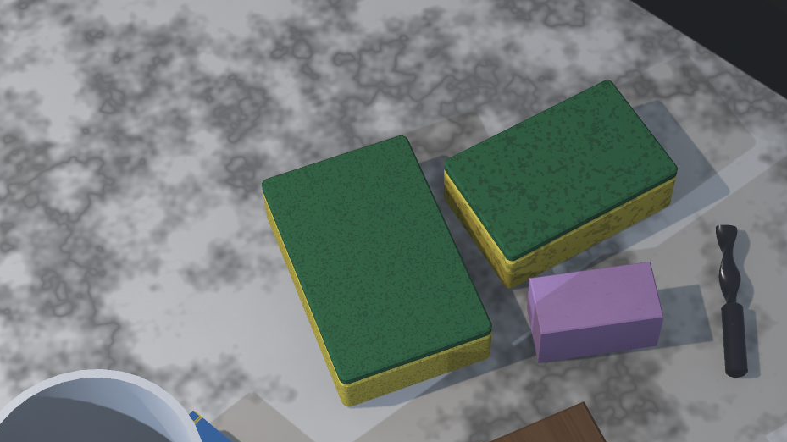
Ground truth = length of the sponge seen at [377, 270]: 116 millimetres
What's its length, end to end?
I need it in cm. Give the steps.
Real size = 11.6 cm (your figure)
No estimate is needed, so the answer is 11.6 cm.
